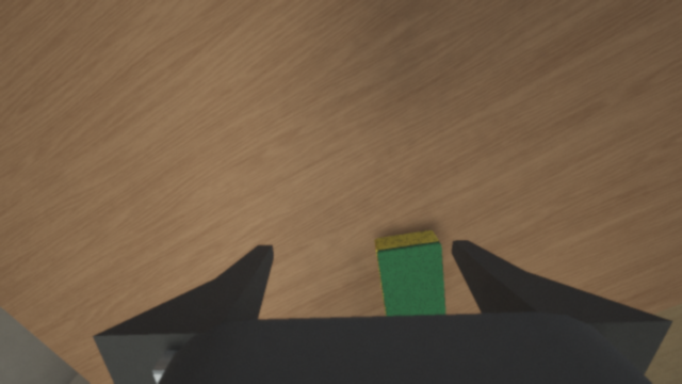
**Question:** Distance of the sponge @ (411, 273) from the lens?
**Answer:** Approx. 30.3 centimeters.

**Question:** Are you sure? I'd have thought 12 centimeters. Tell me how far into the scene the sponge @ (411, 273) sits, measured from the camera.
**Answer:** Approx. 30.3 centimeters.

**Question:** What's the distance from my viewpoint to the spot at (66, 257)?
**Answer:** Approx. 33.8 centimeters.

